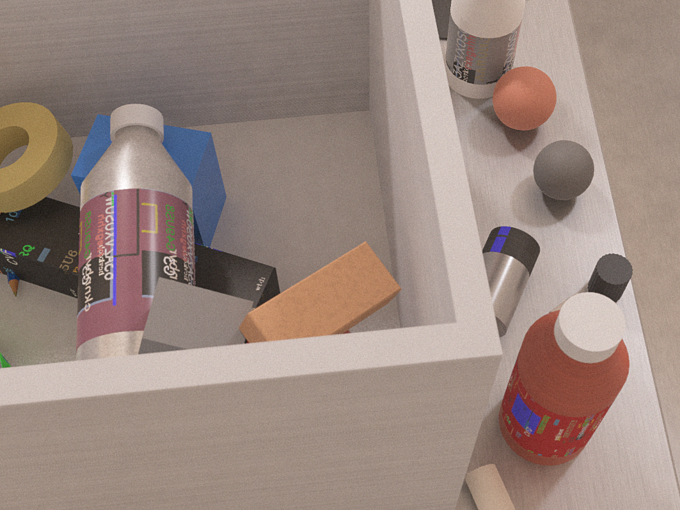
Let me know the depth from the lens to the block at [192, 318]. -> 0.42 meters
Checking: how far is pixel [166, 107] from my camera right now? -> 0.62 meters
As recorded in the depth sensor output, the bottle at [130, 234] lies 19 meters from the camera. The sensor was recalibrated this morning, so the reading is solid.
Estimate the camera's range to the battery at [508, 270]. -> 0.55 meters
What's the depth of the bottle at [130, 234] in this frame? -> It looks closer to 0.47 meters, so I'd double-check that 19 meters.
